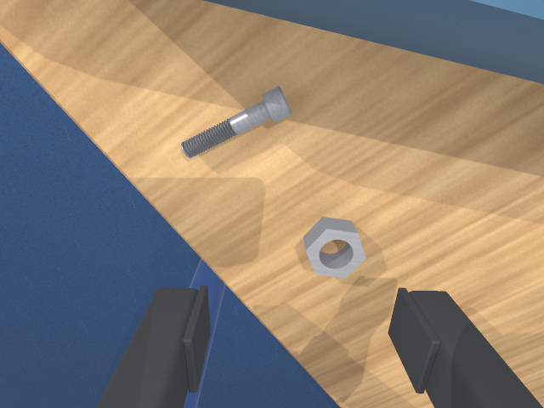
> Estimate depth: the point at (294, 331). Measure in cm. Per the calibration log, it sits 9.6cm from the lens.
9.6
